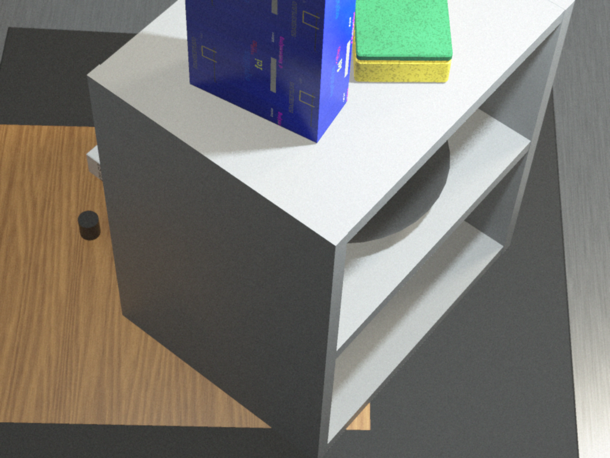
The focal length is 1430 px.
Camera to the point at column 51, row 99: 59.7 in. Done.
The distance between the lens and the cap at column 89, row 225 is 55.1 in.
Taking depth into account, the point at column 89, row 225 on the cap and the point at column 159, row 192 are 11.2 in apart.
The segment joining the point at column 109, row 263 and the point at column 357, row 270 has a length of 12.5 in.
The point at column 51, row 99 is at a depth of 59.7 in.
